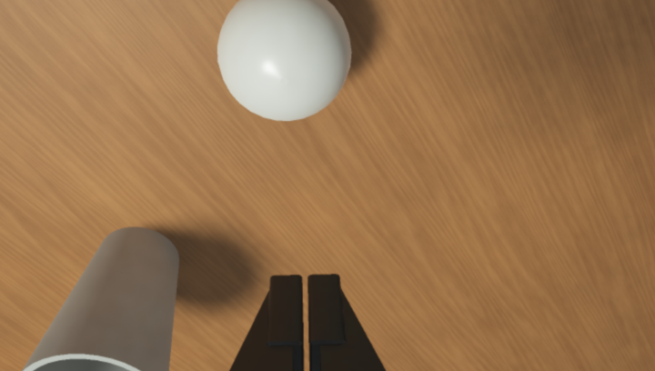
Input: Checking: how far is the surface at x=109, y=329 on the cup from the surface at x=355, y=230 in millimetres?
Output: 148 mm
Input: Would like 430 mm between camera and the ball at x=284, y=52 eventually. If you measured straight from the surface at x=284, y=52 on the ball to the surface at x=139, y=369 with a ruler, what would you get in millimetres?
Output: 151 mm
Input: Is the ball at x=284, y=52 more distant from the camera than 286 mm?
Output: no
